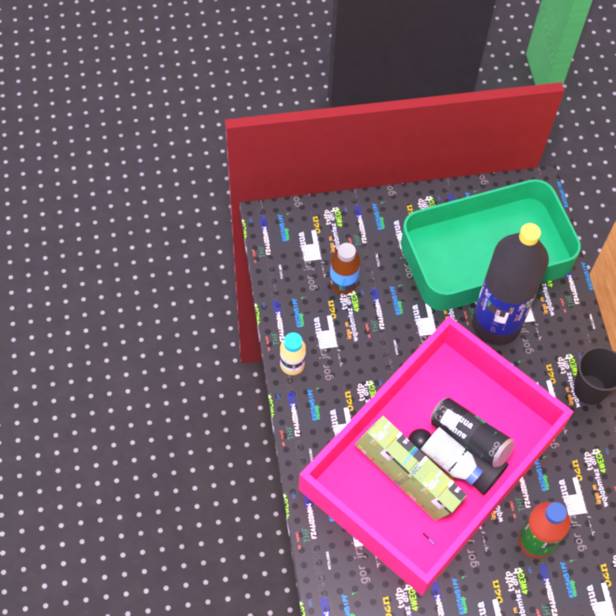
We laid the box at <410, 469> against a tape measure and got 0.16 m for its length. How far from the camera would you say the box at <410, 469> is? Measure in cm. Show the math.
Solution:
Real size = 16.0 cm (from the question)
Edge pixels: (368, 430), (453, 510)
Apparent size = sqrt((453 - 368)^2 + (510 - 430)^2) = 117 px
Focal length: about 1170 px
Depth = focal length * real size / apparent size = 1170 * 16.0 / 117 = 160.0 cm
